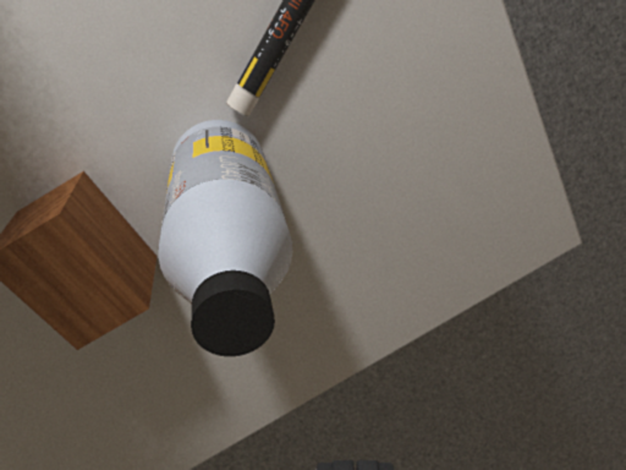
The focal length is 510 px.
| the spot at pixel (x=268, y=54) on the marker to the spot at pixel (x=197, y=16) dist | 4.5 centimetres. |
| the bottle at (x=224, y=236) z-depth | 20.1 centimetres. |
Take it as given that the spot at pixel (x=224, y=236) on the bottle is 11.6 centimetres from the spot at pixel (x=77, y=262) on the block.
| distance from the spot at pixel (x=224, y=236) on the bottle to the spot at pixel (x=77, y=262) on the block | 11.6 centimetres. |
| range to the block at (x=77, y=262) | 27 centimetres. |
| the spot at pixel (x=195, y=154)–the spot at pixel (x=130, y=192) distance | 8.3 centimetres. |
